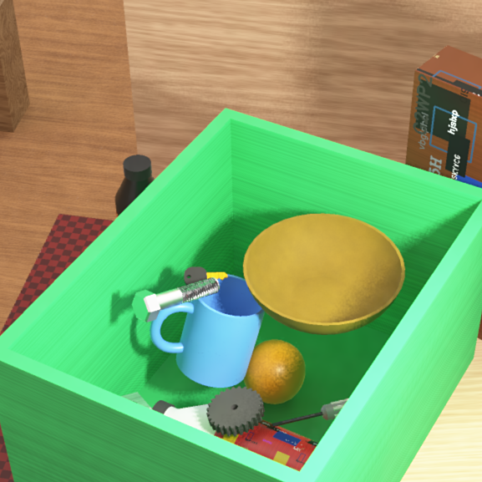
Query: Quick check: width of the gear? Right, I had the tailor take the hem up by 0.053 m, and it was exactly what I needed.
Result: 0.052 m
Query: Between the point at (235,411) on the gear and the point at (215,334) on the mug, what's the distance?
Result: 0.078 m
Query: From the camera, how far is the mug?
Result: 1.151 m
